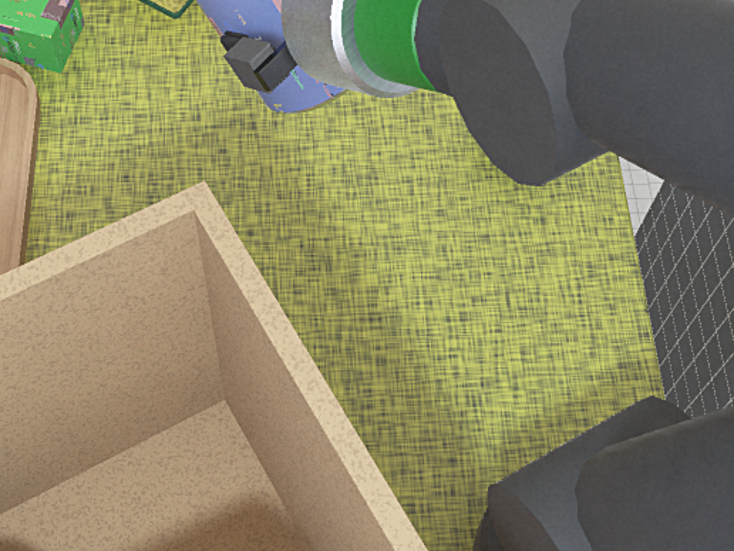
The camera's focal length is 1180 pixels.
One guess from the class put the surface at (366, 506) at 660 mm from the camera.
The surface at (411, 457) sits 665 mm from the camera.
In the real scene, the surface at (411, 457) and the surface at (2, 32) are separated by 374 mm, point to point.
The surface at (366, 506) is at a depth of 431 mm.
